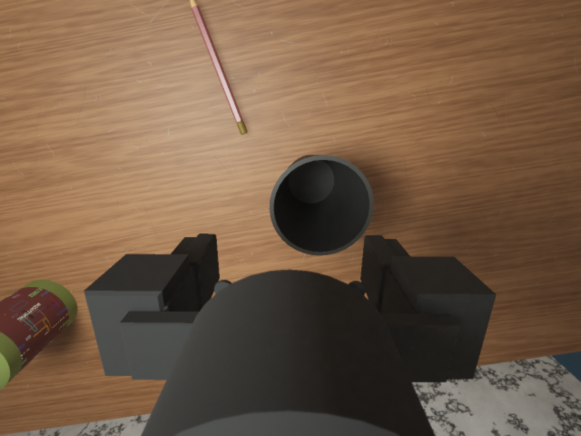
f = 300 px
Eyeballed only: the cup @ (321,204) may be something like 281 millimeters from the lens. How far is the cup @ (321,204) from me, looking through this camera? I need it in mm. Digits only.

300

